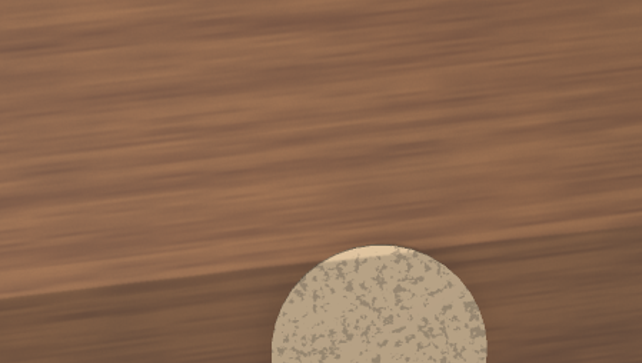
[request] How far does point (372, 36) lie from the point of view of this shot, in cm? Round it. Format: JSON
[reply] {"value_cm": 33}
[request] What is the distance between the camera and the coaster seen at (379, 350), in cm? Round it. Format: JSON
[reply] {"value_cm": 33}
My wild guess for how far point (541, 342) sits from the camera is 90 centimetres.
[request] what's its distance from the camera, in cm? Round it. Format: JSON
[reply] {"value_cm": 34}
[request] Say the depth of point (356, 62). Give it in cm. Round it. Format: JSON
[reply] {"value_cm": 33}
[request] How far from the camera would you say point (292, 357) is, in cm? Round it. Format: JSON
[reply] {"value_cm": 33}
